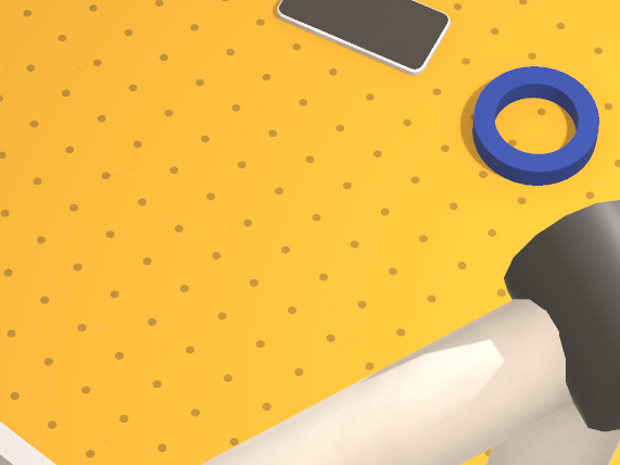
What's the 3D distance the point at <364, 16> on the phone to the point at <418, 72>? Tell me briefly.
It's about 0.08 metres.
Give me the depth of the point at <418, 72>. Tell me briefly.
2.64 metres or so.
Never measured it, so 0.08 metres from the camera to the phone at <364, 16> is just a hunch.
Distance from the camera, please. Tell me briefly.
Roughly 2.67 metres.
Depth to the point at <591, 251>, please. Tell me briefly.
I'd say 1.86 metres.
